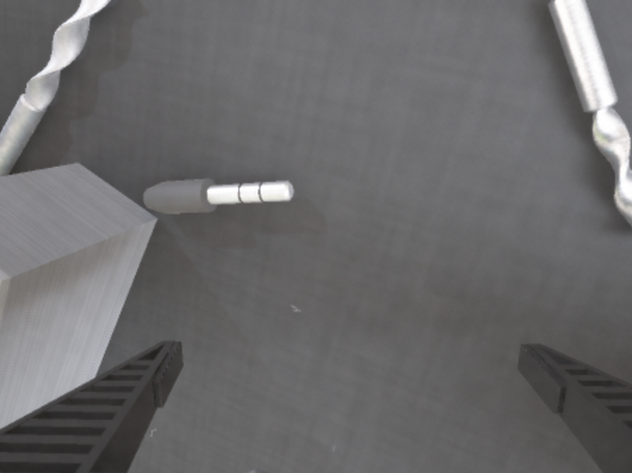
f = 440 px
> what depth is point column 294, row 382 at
16.7 cm
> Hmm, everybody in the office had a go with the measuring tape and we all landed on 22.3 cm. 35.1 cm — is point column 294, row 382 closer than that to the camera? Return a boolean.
true
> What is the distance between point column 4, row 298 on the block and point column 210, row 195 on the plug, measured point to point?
8.7 cm
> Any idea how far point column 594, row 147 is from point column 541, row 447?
12.4 cm
